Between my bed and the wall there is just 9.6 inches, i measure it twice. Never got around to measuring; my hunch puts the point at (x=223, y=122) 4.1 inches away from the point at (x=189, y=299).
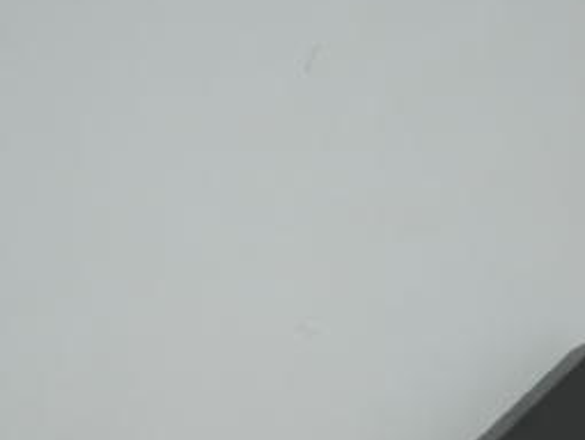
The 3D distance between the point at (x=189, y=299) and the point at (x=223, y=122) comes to 1.8 inches.
